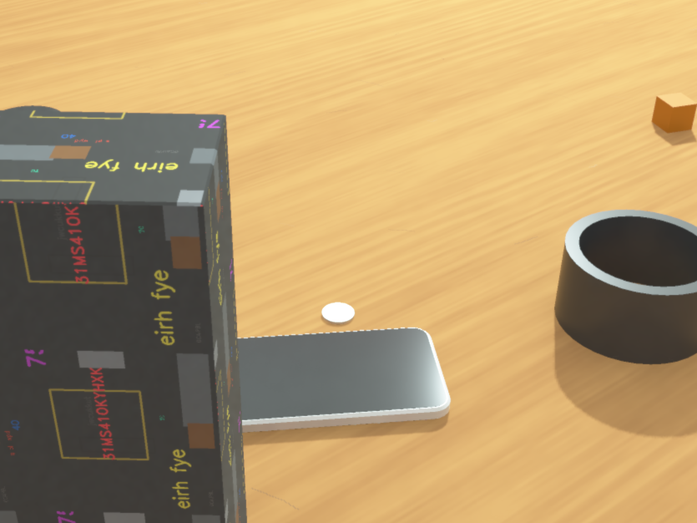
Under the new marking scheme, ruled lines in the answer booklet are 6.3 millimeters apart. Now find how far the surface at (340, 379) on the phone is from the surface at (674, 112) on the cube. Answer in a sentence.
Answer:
A straight line from the surface at (674, 112) on the cube to the surface at (340, 379) on the phone would be 421 millimeters long.
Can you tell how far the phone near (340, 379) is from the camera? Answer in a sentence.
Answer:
Seen from the camera, the phone near (340, 379) lies at a depth of 553 millimeters.
